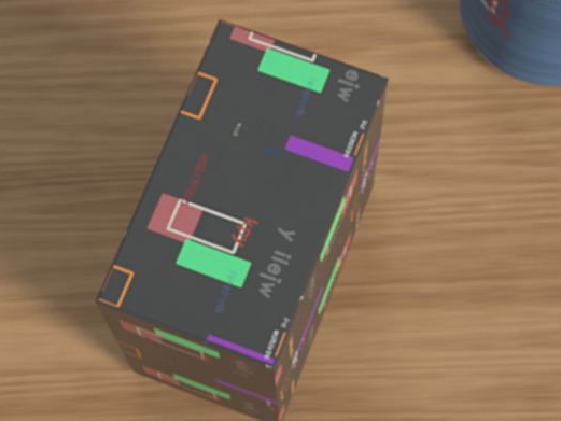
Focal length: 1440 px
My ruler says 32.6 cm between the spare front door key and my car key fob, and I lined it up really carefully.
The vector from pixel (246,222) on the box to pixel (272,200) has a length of 0.8 cm.
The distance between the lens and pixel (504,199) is 40.9 cm.
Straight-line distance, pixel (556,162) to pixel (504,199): 1.9 cm.
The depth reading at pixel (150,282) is 32.2 cm.
